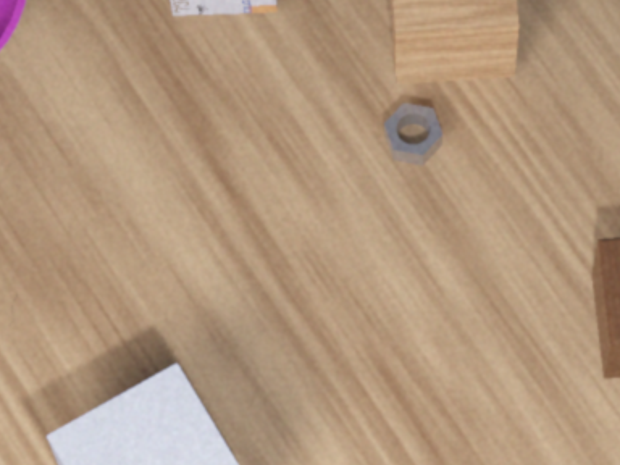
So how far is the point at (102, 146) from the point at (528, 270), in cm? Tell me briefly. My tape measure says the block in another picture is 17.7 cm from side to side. Between the point at (102, 146) and the point at (528, 270), the distance is 16.5cm.
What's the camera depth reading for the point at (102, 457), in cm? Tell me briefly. The z-distance from the camera to the point at (102, 457) is 98.7cm.
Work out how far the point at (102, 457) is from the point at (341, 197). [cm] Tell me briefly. Between the point at (102, 457) and the point at (341, 197), the distance is 14.9cm.
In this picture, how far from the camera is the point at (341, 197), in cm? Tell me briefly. The z-distance from the camera to the point at (341, 197) is 107.3cm.
